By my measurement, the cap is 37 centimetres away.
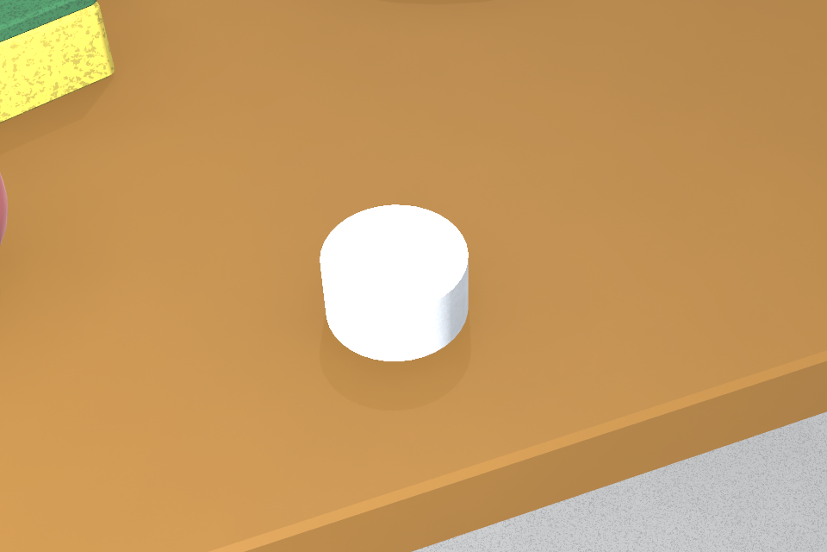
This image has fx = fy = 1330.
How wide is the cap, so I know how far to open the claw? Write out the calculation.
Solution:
Distance: about 37.0 cm, as given
Opposite edges: (323, 285), (468, 280)
Apparent size = sqrt((468 - 323)^2 + (285 - 280)^2) = 145 px
Actual size = distance * apparent size / focal length = 37.0 * 145 / 1330 = 4.0 cm
